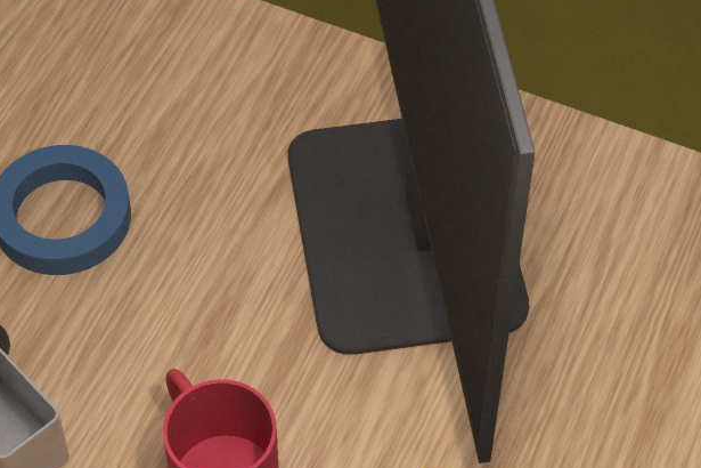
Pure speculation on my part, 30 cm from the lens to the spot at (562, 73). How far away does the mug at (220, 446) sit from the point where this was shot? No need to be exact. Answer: 143 cm
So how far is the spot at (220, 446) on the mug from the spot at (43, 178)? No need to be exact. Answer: 29 cm
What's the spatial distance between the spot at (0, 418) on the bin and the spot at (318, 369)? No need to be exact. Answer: 25 cm
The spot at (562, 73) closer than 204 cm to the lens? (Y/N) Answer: N
